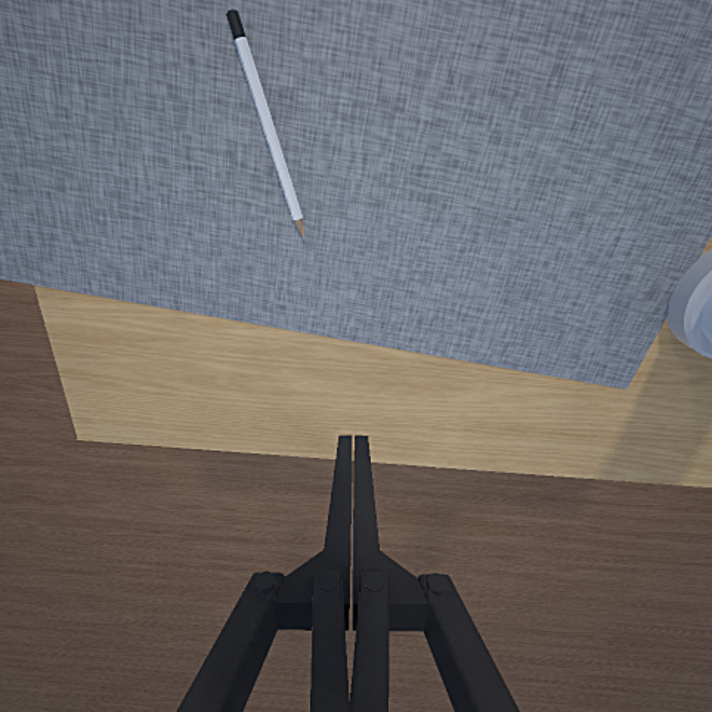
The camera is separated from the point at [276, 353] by 33.5cm.
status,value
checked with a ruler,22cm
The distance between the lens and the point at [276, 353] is 22cm.
